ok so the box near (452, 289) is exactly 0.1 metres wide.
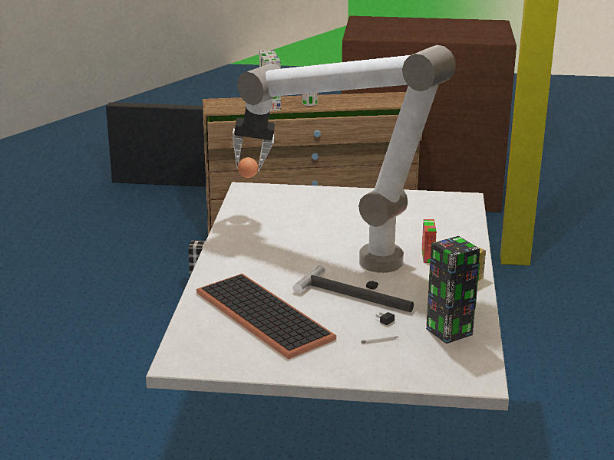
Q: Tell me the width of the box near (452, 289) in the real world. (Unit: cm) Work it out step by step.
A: Real size = 10.0 cm (your figure)
So the width is 10.0 cm.
